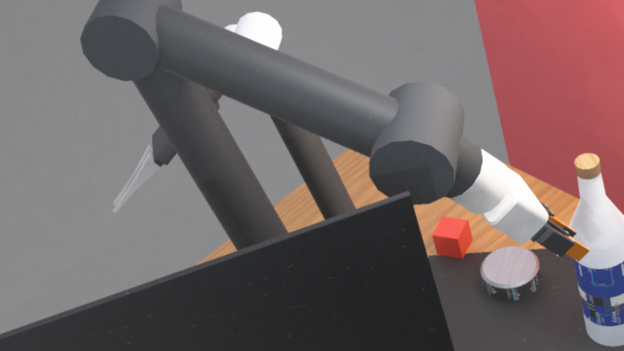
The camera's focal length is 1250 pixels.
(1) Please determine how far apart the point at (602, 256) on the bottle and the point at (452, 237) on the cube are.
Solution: 0.33m
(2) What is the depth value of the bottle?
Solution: 1.59m
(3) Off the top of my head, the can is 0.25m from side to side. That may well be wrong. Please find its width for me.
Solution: 0.08m
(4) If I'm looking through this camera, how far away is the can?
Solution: 1.8m
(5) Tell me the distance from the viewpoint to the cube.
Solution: 1.89m
